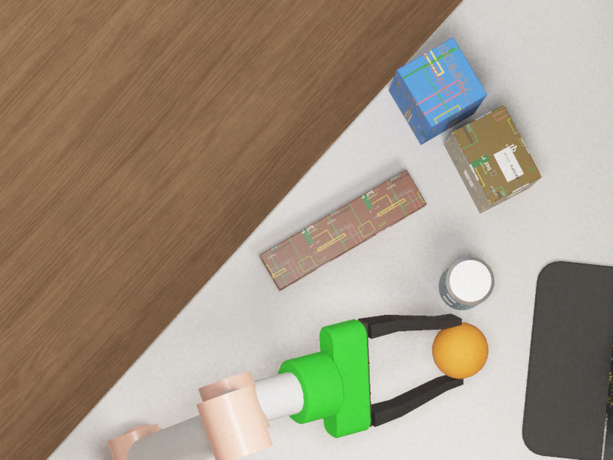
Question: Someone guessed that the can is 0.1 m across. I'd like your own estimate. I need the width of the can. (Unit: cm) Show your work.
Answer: Depth ≈ 333.8 cm
Edge pixels: (449, 266), (483, 300)
Size in the image = √((483 − 449)² + (300 − 266)²) = 48 px
Focal length ≈ 3080 px
Actual size = depth × size in the image / focal length = 333.8 × 48 / 3080 = 5.2 cm
